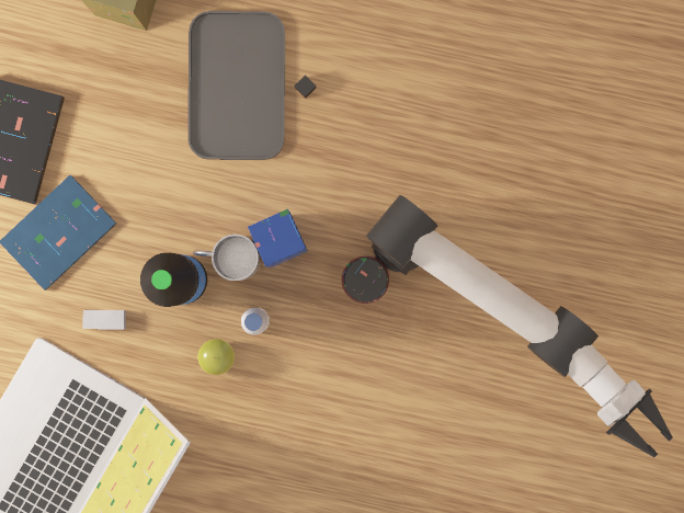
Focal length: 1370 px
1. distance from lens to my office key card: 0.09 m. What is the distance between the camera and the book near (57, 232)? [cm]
242 cm.
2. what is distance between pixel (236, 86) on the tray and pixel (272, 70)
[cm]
7 cm.
